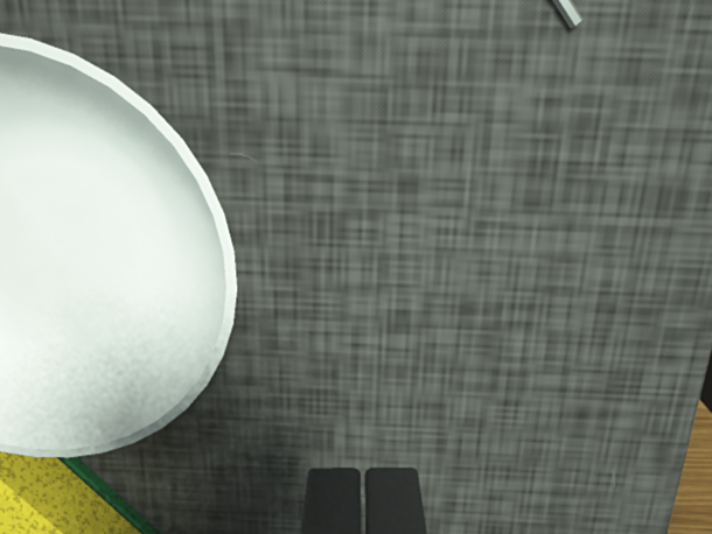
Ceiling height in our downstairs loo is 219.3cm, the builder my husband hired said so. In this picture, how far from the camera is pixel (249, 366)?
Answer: That's 22.4cm.
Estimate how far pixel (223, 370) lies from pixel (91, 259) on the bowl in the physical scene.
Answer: I'd say 5.9cm.
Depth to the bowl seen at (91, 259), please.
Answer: The depth is 20.8cm.
